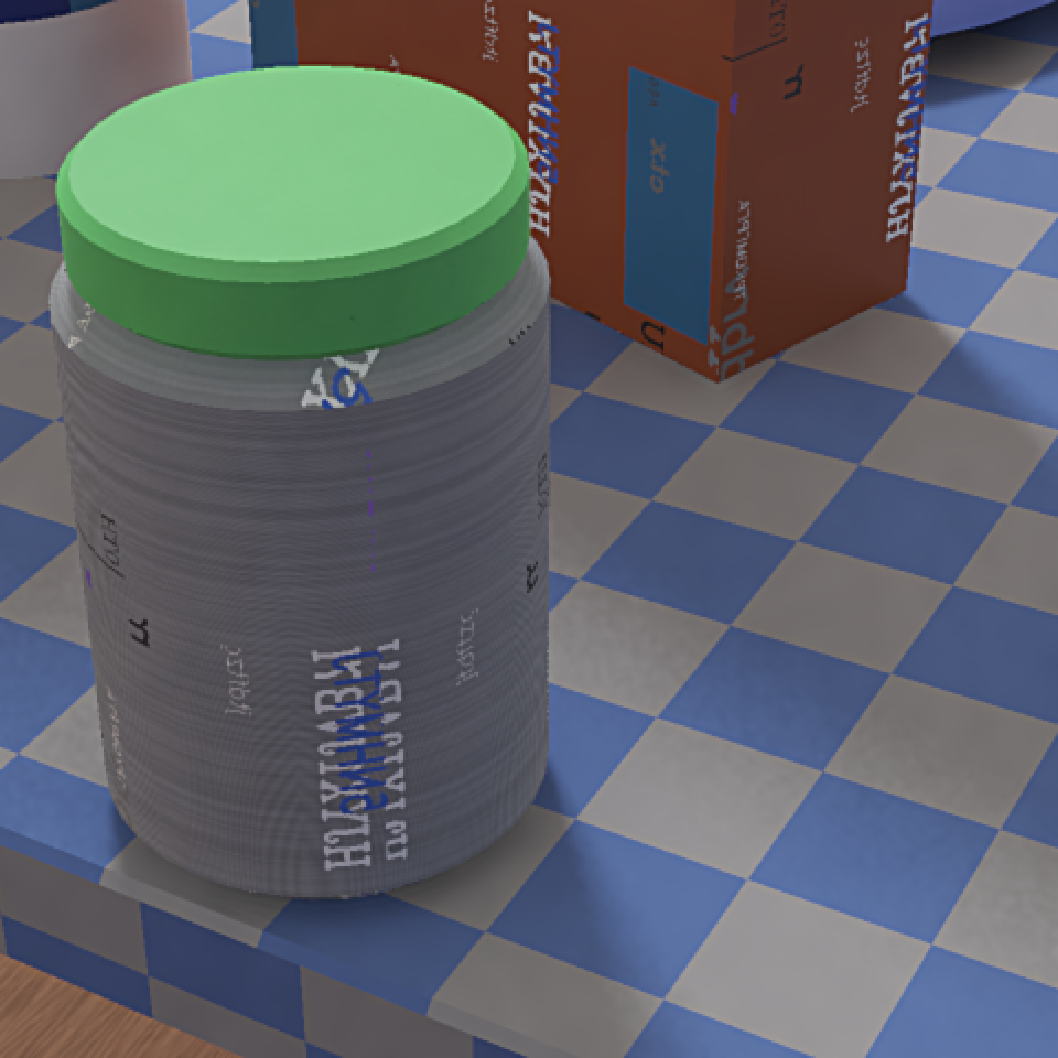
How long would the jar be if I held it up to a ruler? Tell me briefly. Estimated 12.7 centimetres.
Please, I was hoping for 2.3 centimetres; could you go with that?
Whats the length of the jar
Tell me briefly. It measures roughly 12.7 centimetres.
